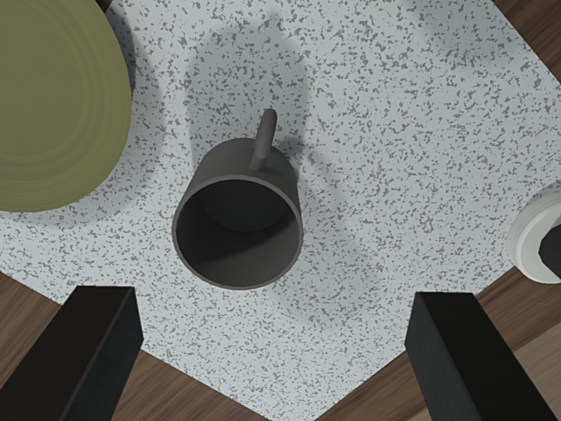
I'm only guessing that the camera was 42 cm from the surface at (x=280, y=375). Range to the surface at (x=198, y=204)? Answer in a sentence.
It's roughly 34.5 cm from the lens.
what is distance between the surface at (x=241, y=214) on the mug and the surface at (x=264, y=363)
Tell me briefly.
approx 19.1 cm
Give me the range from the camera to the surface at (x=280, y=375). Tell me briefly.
45.4 cm from the camera.
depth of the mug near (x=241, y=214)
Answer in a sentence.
It's 35.9 cm away.
